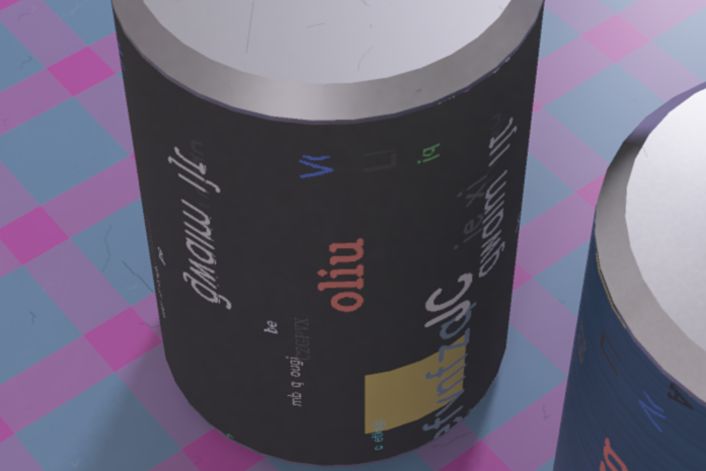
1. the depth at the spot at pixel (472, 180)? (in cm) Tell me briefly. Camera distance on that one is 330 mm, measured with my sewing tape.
The distance from the camera to the spot at pixel (472, 180) is 33 centimeters.
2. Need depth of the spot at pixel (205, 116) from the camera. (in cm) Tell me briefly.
The distance between the lens and the spot at pixel (205, 116) is 31 centimeters.
